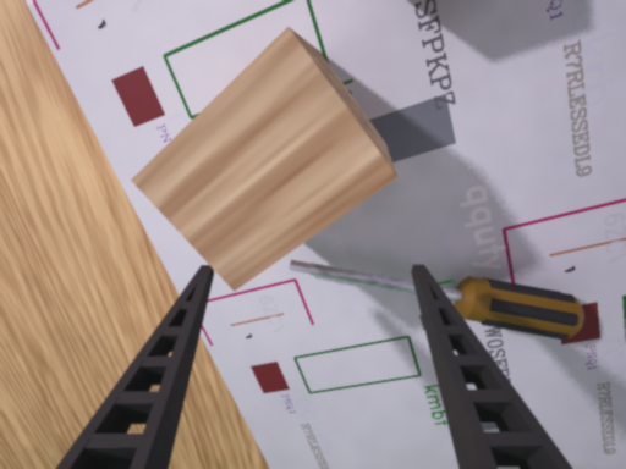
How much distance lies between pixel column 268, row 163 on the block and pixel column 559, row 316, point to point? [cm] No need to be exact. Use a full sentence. Measured point to point, pixel column 268, row 163 on the block and pixel column 559, row 316 are 14 centimetres apart.
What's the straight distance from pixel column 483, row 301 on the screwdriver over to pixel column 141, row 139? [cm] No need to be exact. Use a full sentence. Measured in 3D, the distance from pixel column 483, row 301 on the screwdriver to pixel column 141, row 139 is 17 centimetres.
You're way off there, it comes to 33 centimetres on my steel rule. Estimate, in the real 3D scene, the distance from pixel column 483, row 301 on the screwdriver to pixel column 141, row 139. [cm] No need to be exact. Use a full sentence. Going straight from pixel column 483, row 301 on the screwdriver to pixel column 141, row 139 covers 33 centimetres.
